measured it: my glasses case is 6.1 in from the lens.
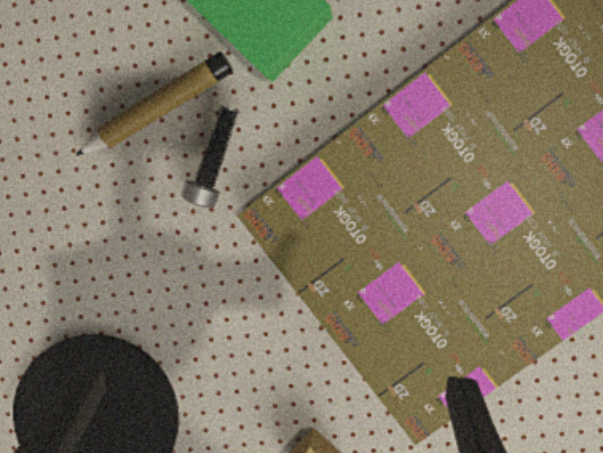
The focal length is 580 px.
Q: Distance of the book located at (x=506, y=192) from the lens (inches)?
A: 11.5 in
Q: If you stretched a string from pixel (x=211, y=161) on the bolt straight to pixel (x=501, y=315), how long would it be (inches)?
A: 6.8 in
